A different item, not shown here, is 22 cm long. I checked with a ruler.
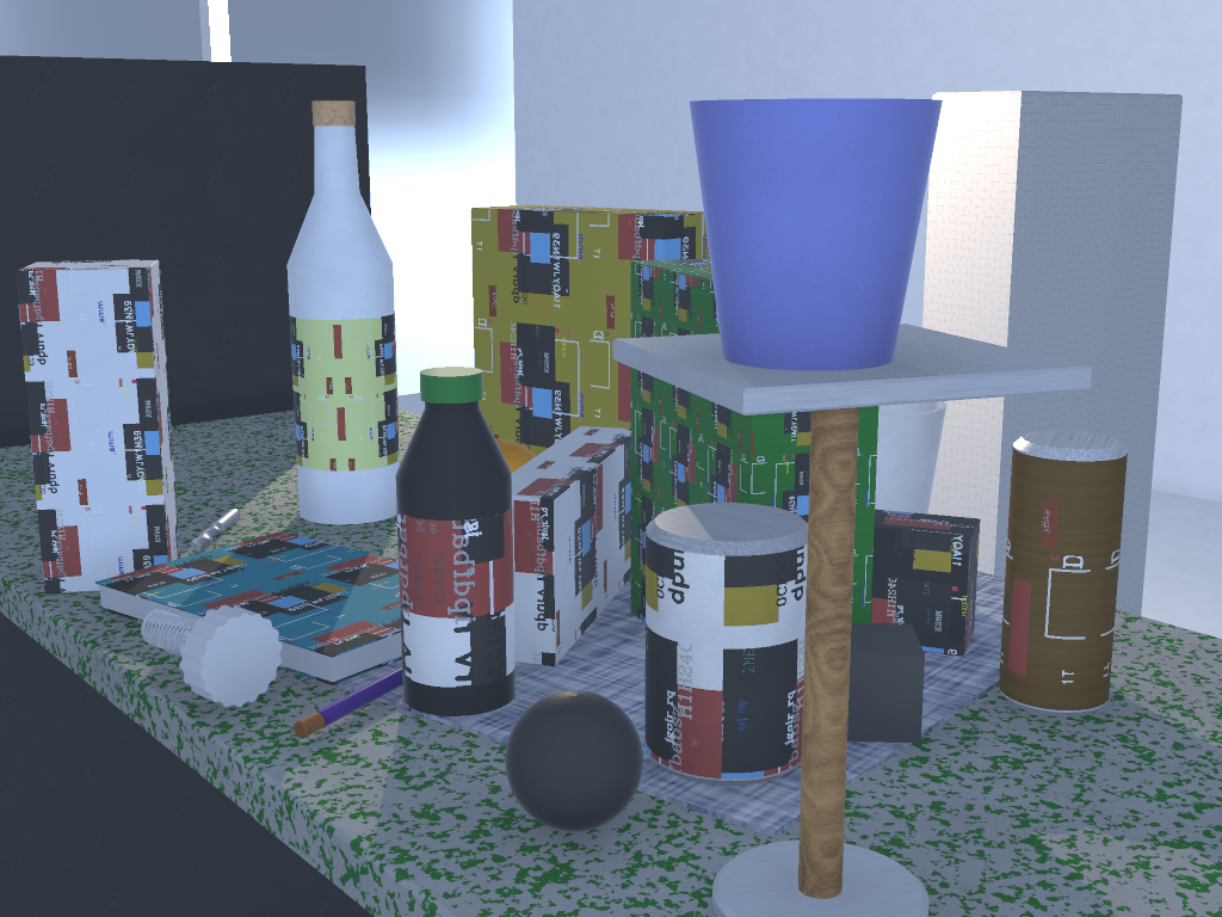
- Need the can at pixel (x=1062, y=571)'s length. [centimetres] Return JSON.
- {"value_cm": 13.9}
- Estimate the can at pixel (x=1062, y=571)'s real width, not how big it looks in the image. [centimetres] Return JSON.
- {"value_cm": 5.2}
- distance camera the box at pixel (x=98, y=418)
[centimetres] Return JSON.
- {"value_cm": 89.2}
